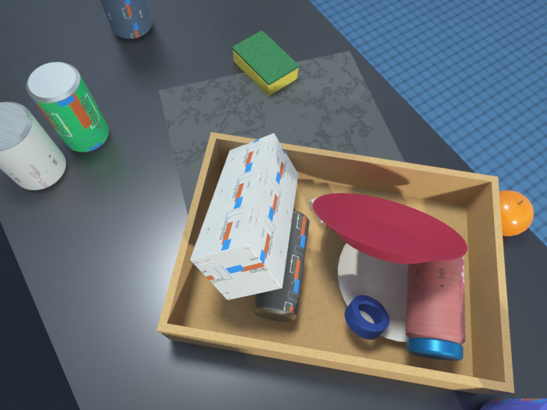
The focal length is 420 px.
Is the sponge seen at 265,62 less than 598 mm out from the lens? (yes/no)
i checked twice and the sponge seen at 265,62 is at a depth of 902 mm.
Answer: No.
